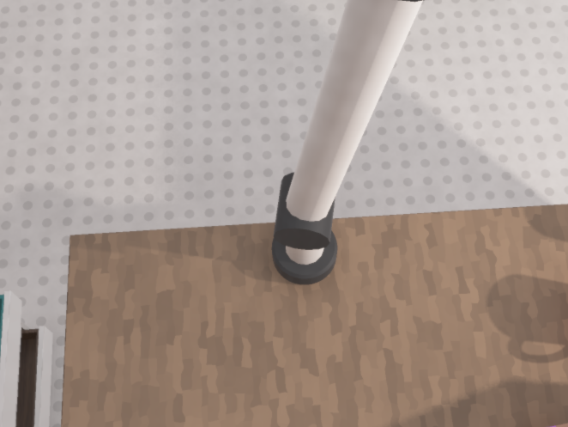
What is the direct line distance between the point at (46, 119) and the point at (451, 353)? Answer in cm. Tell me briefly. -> ~143 cm
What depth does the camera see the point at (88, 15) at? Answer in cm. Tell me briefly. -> Its depth is about 224 cm.
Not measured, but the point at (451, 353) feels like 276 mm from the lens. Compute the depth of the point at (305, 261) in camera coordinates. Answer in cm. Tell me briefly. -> Its depth is about 105.5 cm.
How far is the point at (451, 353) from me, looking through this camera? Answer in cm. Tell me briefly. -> The camera is 104.9 cm from the point at (451, 353).
